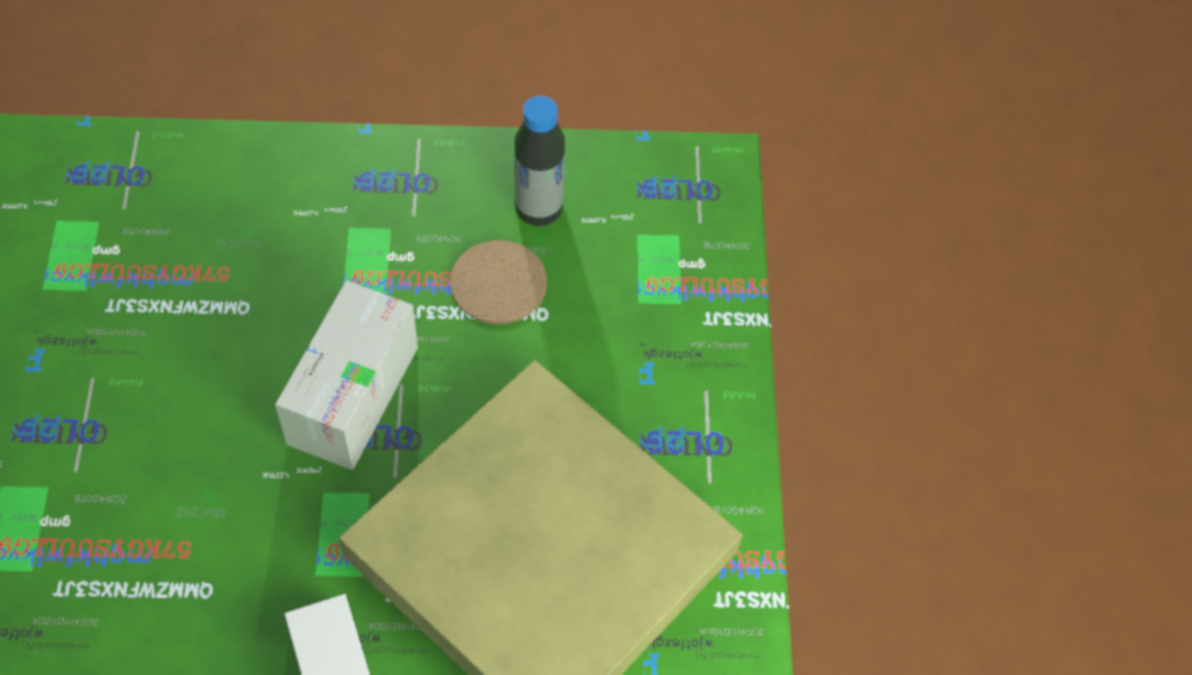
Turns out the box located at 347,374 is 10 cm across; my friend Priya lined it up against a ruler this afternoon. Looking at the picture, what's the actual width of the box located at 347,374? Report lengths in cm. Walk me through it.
Actual size = 10.0 cm (from the question)
Answer: 10.0 cm
